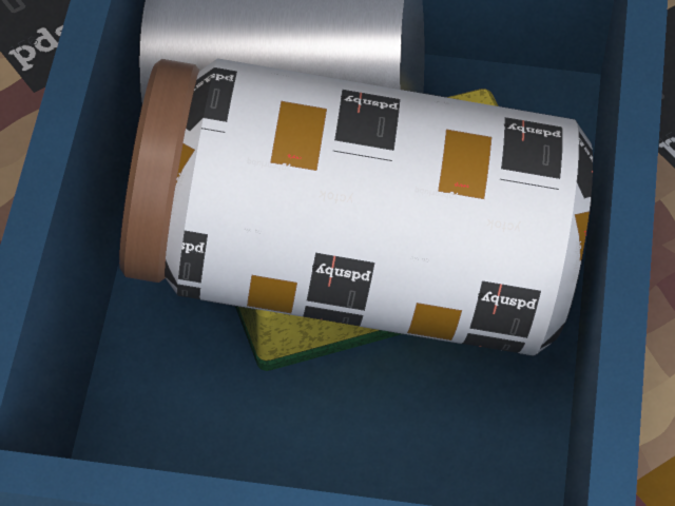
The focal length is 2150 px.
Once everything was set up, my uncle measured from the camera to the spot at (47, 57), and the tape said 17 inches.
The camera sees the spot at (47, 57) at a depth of 17 inches.
